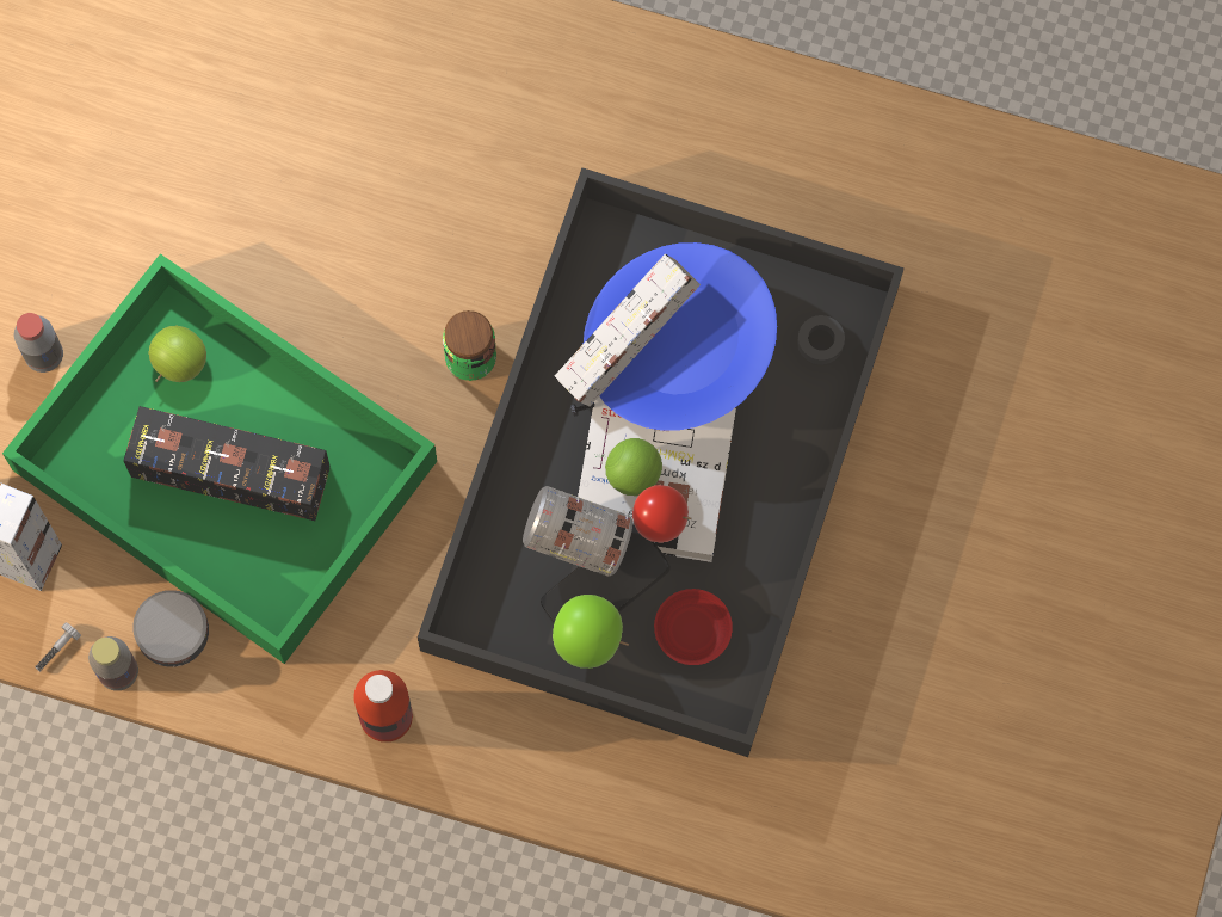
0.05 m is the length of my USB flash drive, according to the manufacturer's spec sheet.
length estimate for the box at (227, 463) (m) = 0.23
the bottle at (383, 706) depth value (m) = 3.76
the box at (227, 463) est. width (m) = 0.08
